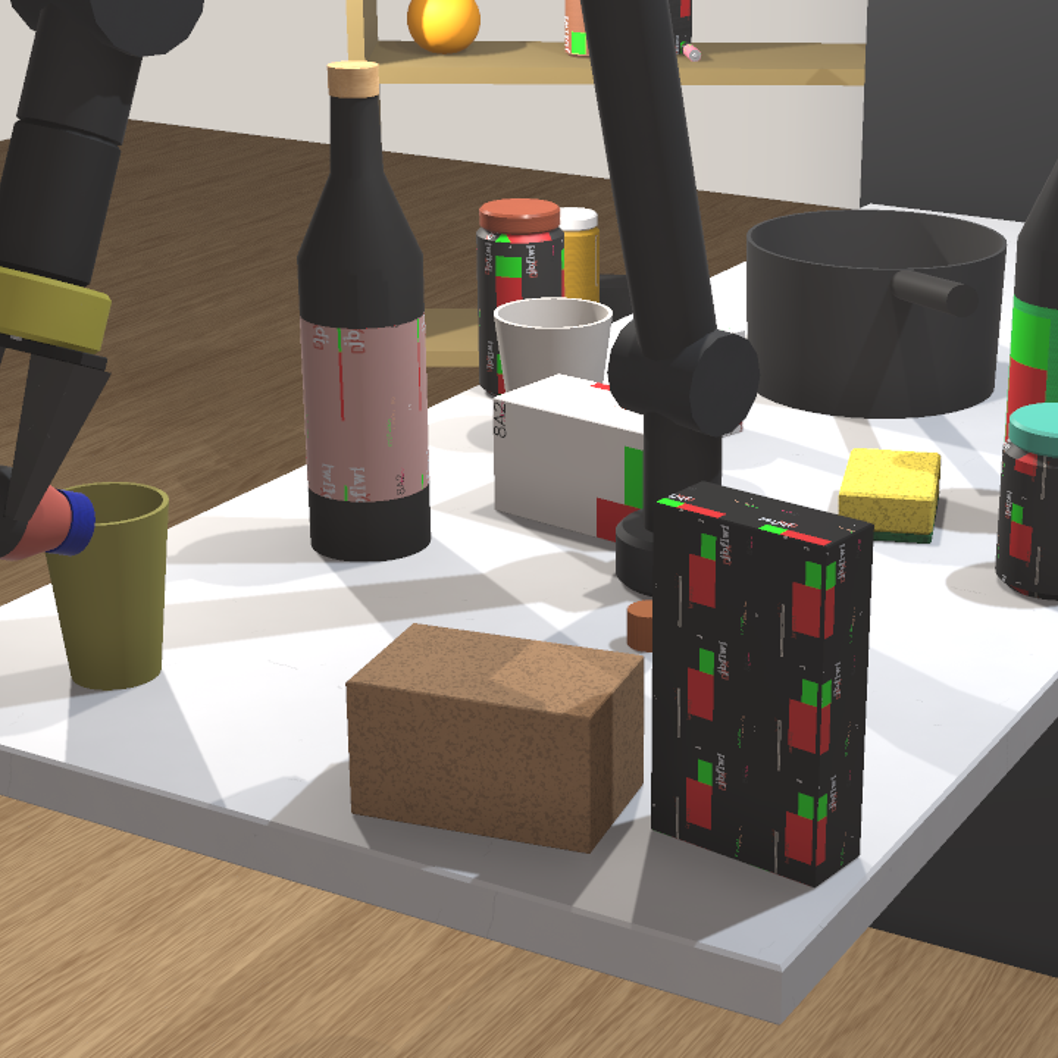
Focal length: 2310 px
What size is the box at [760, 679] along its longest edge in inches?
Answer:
Maybe 6.8 inches.
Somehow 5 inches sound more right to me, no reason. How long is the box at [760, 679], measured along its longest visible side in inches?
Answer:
I'd say 6.8 inches.
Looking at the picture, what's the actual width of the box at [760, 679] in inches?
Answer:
Probably around 4 inches.
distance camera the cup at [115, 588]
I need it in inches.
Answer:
About 48.2 inches.
